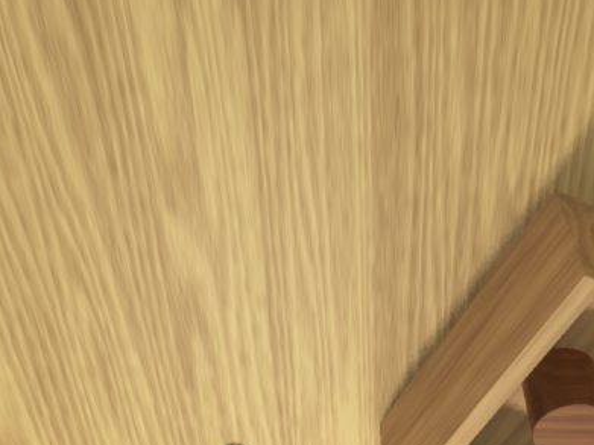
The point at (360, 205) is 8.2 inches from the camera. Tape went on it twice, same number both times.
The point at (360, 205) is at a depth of 8.2 inches.
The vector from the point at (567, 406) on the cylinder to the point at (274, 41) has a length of 4.8 inches.
